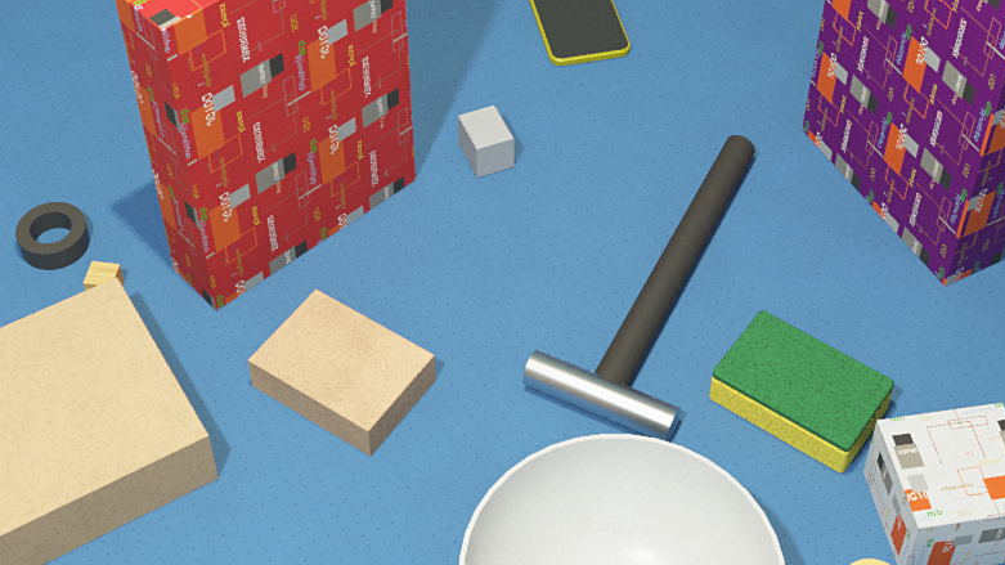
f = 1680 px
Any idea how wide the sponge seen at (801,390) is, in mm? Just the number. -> 76
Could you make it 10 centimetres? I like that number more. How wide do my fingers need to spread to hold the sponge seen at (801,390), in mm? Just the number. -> 76
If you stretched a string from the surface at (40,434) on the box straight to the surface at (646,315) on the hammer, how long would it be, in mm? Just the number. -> 429
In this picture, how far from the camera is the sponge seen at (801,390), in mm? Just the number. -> 1160
